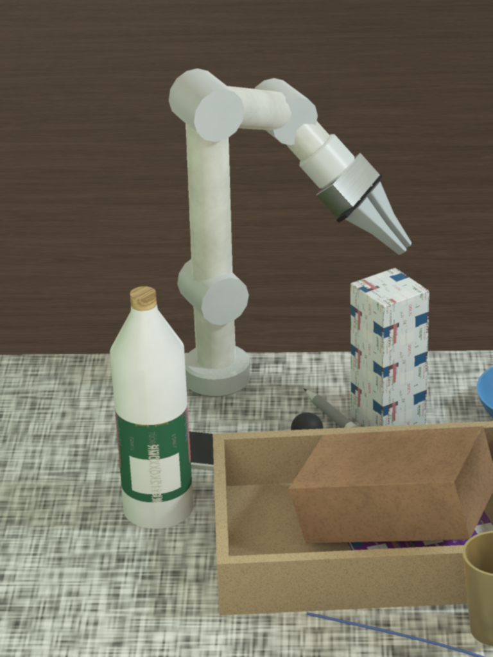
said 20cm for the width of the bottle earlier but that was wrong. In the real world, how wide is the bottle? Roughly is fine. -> 9cm
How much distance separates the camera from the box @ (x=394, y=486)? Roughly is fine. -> 206cm
